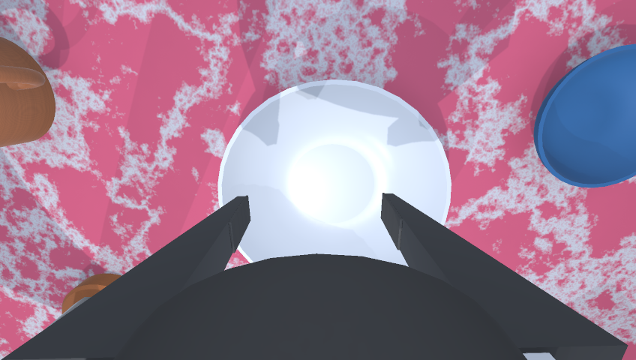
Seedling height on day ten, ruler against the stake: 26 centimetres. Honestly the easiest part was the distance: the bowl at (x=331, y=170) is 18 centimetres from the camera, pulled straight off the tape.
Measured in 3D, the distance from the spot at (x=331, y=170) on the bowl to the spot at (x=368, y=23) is 9 centimetres.
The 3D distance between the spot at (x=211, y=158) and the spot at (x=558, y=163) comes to 22 centimetres.
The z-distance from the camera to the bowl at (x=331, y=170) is 18 centimetres.
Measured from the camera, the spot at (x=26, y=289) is 22 centimetres away.
